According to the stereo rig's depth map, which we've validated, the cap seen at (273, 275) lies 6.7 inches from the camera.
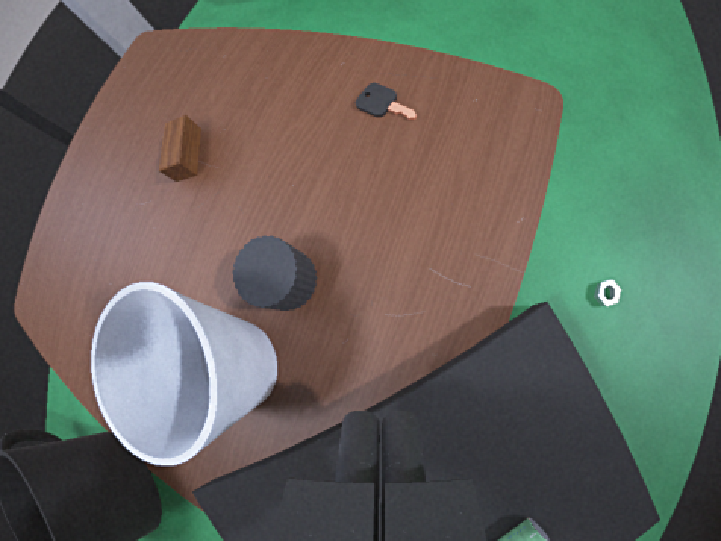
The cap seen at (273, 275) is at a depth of 6.7 inches.
